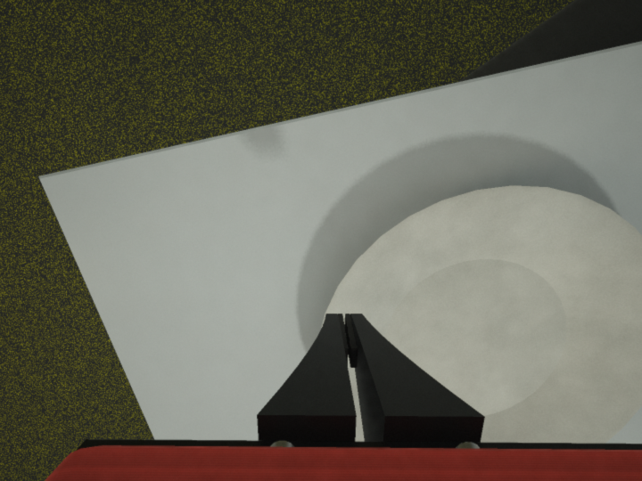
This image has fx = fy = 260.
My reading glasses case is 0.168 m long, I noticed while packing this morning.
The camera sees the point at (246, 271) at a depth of 0.177 m.
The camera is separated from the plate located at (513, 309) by 0.177 m.
